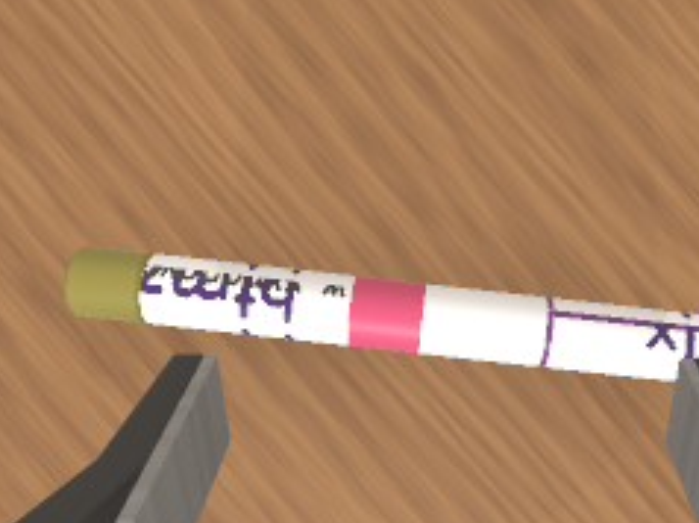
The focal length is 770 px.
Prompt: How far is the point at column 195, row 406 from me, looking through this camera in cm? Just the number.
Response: 11.4

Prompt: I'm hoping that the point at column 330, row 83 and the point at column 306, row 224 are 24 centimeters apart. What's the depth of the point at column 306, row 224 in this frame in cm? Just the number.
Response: 14.7

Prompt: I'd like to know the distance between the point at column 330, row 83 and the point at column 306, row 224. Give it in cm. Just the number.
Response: 2.7

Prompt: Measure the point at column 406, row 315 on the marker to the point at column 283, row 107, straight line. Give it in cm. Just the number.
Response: 4.7

